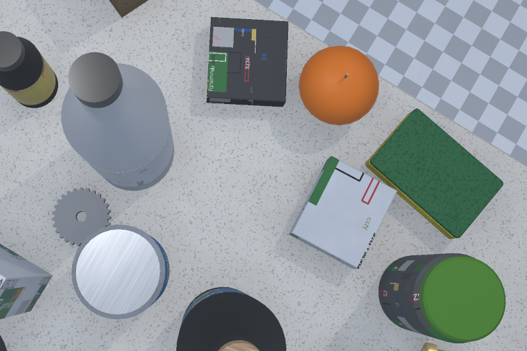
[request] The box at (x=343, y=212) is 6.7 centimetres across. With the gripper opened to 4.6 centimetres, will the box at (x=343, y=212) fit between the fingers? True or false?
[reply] false
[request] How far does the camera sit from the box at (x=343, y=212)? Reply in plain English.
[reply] The depth is 70 centimetres.
